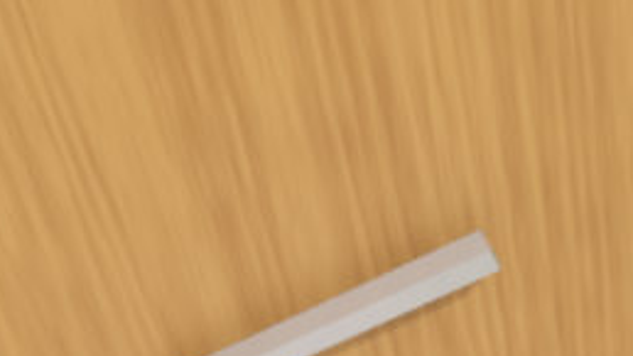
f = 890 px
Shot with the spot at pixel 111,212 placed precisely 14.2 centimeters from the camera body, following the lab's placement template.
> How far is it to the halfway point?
7.1 centimeters.
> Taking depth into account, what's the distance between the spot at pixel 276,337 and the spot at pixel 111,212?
Around 3.5 centimeters.
